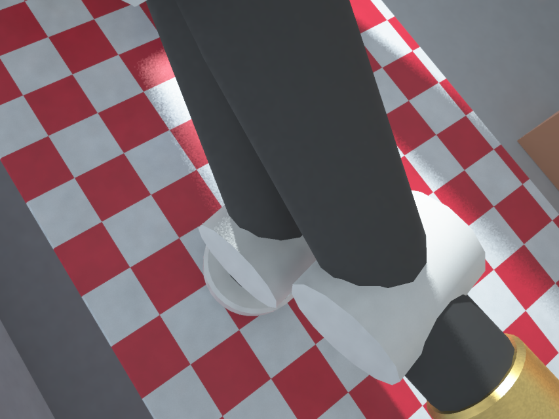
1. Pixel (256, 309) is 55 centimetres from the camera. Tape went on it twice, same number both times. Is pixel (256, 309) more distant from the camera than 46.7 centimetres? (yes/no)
yes
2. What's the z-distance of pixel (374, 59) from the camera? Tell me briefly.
The range from the camera to pixel (374, 59) is 76.5 centimetres.
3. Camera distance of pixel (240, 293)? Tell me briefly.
The distance between the lens and pixel (240, 293) is 55.1 centimetres.
